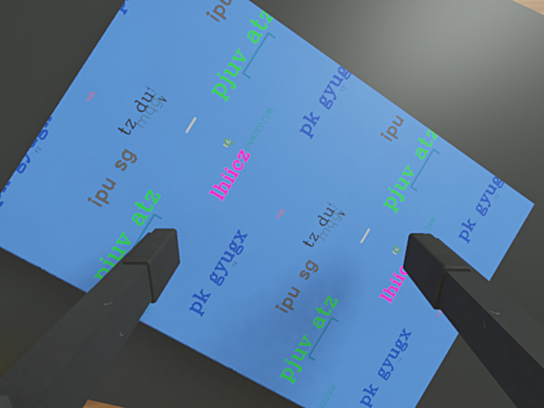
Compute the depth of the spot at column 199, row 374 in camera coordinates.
14.6 cm.
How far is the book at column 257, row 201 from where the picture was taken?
12.6 cm.
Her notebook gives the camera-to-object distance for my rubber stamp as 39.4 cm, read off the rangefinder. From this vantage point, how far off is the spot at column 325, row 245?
13 cm.
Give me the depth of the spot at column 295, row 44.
12.5 cm.
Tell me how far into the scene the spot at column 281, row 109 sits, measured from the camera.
12.5 cm.
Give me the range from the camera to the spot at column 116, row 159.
11.8 cm.
